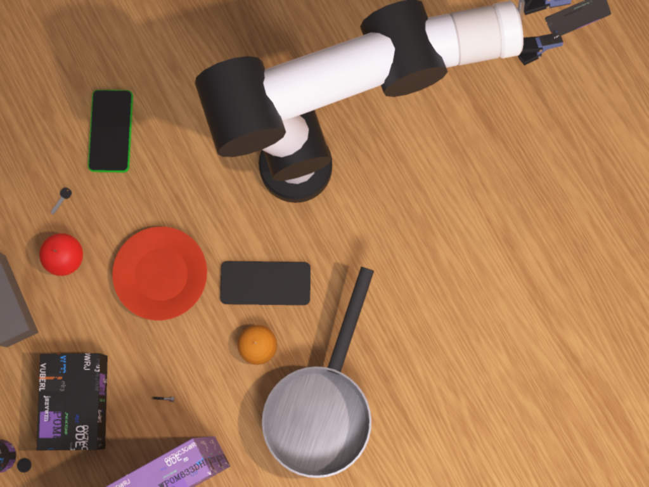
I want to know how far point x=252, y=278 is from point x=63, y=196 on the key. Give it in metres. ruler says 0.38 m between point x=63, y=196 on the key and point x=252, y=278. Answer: 0.38 m.
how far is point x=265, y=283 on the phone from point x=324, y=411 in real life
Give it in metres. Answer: ~0.25 m.
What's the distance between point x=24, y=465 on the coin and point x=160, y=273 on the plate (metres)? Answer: ~0.41 m.
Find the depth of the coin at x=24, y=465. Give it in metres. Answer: ~1.82 m.
